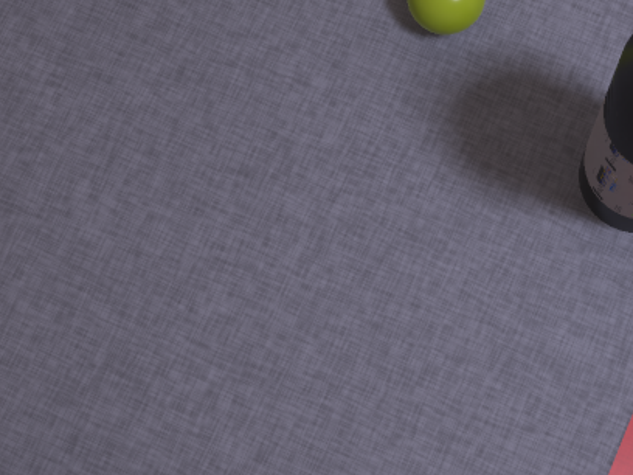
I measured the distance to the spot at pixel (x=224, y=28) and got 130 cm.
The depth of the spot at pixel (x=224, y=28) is 130 cm.
